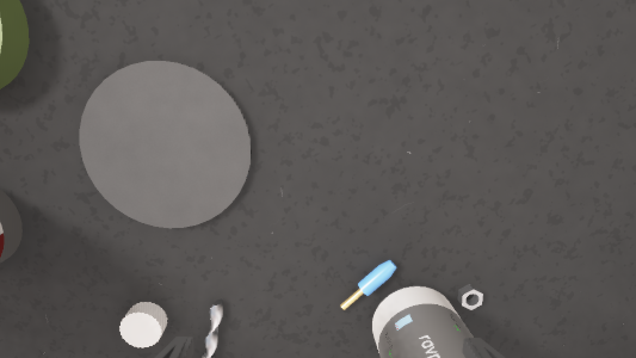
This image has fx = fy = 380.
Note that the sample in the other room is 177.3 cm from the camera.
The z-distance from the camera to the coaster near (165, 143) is 21 cm.
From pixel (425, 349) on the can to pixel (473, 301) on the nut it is 7.6 cm.
